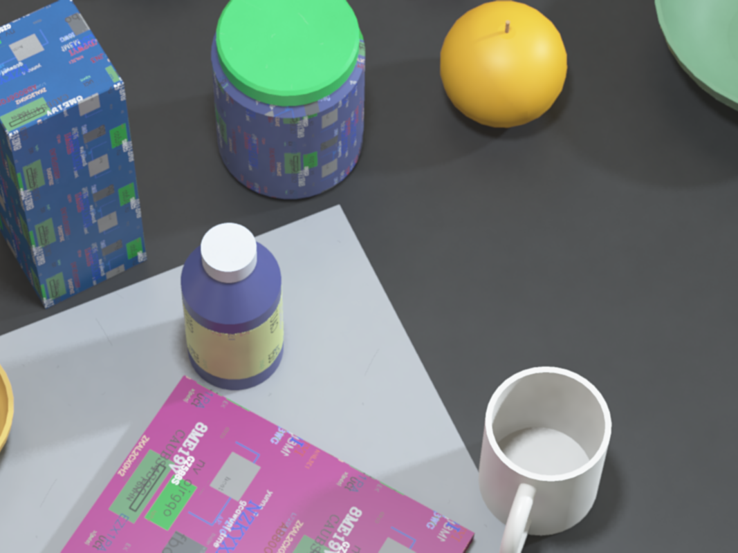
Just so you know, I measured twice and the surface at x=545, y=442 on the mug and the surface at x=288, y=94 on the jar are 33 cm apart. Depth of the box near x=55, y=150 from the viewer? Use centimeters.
180 cm.
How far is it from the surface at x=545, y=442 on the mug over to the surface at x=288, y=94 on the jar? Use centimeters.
33 cm.
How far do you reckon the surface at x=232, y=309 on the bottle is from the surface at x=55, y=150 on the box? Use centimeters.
17 cm.
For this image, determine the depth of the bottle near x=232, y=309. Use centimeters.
184 cm.
